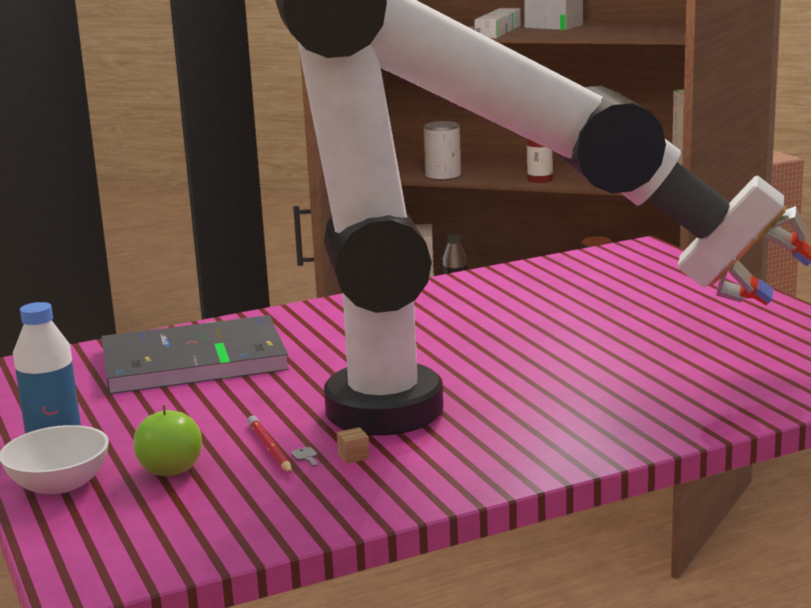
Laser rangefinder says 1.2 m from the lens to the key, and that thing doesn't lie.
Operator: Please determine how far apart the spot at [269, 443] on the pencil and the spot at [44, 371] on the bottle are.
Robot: About 0.2 m.
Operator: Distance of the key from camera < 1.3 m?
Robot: Yes.
